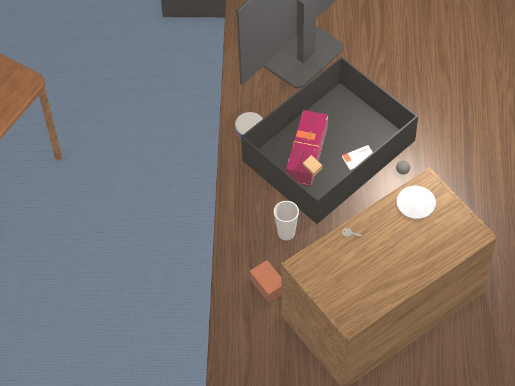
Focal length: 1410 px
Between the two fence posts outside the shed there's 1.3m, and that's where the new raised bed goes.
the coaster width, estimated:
0.1m
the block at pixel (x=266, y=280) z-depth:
3.75m
